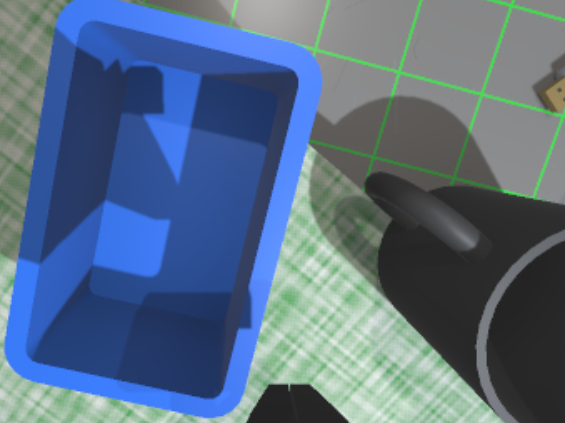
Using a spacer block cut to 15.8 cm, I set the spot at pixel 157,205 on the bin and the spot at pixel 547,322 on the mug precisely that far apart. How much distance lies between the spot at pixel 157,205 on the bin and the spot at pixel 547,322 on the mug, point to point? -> 15.8 cm
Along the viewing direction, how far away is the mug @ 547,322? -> around 16.9 cm
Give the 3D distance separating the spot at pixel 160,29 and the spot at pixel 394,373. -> around 17.2 cm
